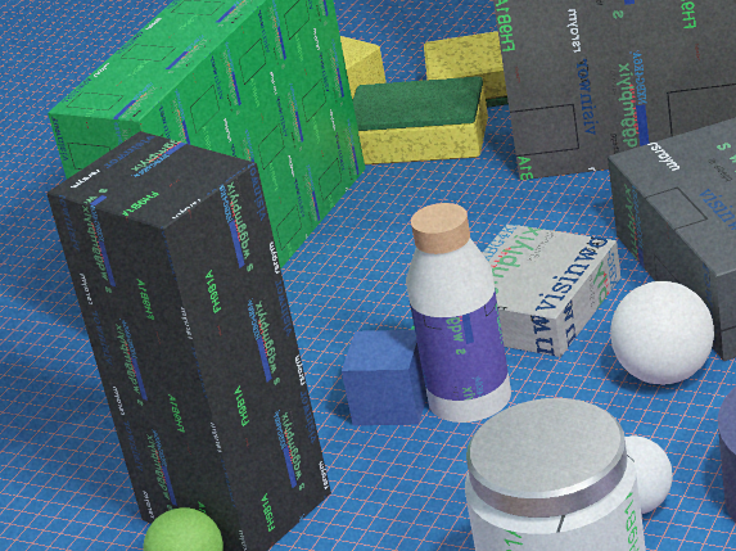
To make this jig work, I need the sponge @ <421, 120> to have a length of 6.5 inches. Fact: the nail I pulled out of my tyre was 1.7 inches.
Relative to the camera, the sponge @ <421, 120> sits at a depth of 53.6 inches.
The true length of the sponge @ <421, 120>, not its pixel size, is 3.4 inches.
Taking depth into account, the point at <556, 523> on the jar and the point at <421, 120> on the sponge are 19.4 inches apart.
